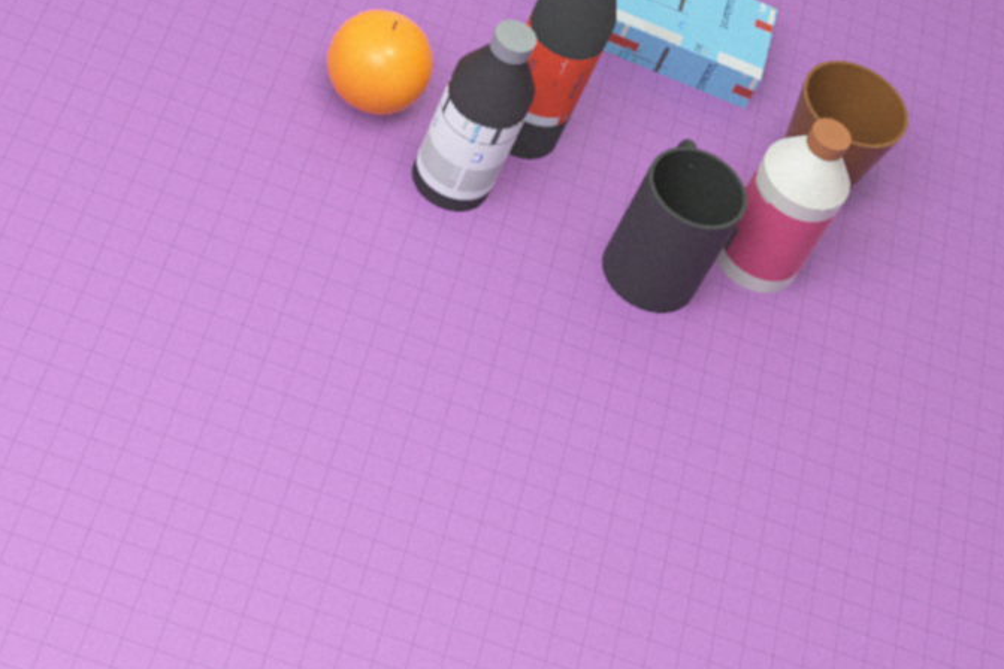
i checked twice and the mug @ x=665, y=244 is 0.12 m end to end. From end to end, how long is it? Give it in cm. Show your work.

Actual size = 12.0 cm, as given
So the length is 12.0 cm.
